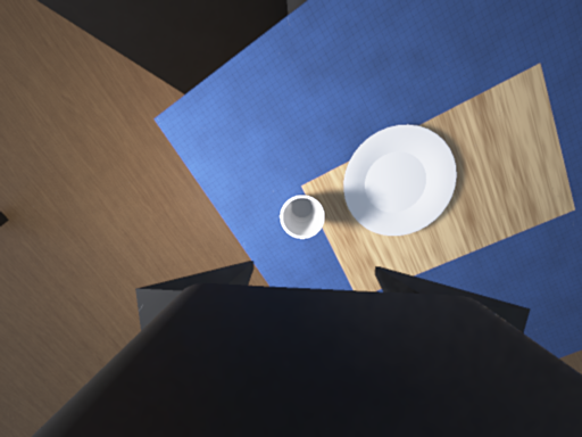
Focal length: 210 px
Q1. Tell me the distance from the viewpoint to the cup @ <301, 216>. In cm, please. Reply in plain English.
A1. About 41.9 centimetres.

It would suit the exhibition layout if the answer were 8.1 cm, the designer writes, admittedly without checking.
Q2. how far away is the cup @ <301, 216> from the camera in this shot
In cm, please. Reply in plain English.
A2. The depth is 41.9 centimetres.

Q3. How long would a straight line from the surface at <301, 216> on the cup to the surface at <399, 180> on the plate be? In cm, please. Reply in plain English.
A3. Around 19.7 centimetres.

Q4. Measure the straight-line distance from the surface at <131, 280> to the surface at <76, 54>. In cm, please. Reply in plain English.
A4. 132.2 centimetres

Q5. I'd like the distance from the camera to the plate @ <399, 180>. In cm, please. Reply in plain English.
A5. Roughly 39.4 centimetres.

